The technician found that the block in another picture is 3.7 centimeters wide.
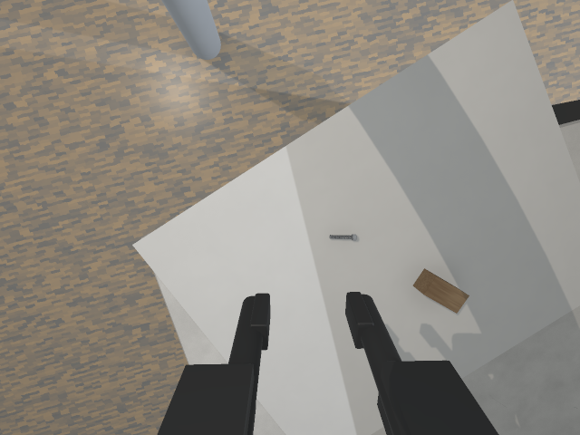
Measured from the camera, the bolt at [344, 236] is 33.8 centimeters away.
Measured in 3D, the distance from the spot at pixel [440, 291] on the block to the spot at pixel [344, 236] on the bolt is 13.4 centimeters.
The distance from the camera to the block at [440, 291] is 34.2 centimeters.
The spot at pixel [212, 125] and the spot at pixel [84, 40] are 41.6 centimeters apart.
